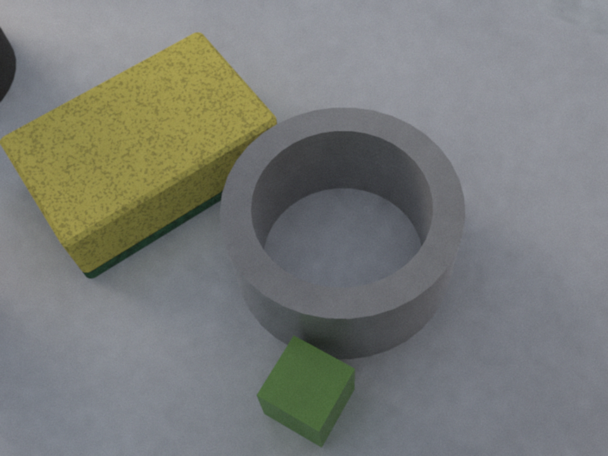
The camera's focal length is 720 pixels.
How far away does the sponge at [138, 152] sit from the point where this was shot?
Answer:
~335 mm.
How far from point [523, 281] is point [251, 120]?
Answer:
~147 mm.
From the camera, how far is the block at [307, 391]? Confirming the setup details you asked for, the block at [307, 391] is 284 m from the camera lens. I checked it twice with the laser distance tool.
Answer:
Roughly 284 mm. The 284 m figure must have the wrong number or unit.
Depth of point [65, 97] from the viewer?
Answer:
~401 mm.
